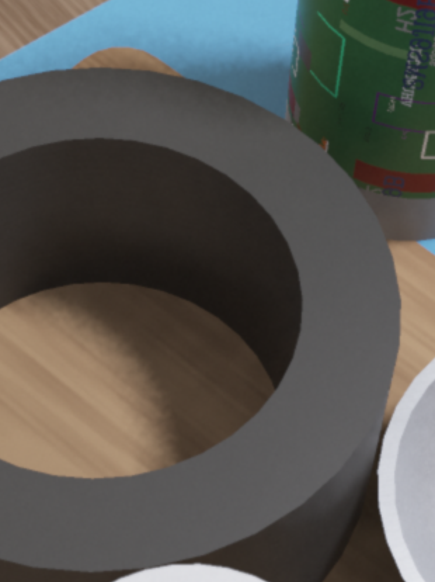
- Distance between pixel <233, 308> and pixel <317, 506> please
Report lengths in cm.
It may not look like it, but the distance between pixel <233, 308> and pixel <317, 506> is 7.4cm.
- 7.4cm
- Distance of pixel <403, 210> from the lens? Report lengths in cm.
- 40cm
